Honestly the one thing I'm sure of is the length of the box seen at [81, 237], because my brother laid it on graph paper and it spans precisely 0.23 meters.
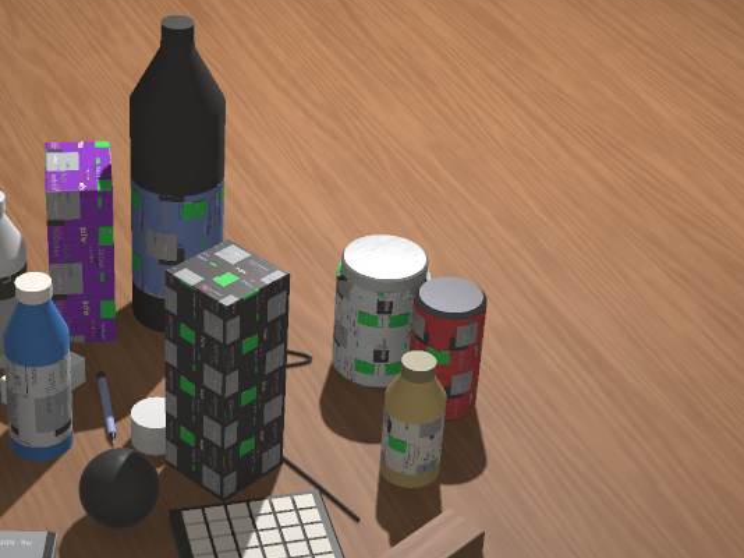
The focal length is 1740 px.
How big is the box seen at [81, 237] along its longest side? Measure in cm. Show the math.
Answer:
Physical size ≈ 23.0 cm, as given
No estimate is needed, so the answer is 23.0 cm.
